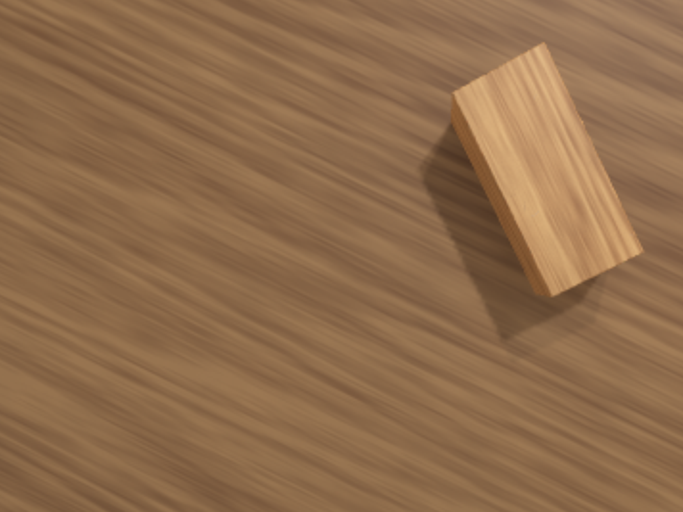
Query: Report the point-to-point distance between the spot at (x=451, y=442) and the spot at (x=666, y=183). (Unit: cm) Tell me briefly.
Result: 19.2 cm or so.
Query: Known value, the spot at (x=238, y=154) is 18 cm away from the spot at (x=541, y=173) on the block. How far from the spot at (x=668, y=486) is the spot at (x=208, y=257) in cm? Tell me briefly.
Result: It comes to 31.5 cm.
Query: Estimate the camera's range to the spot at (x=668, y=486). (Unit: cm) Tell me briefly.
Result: That's 26.1 cm.
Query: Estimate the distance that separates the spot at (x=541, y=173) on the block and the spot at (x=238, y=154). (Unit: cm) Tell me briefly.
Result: It comes to 18 cm.
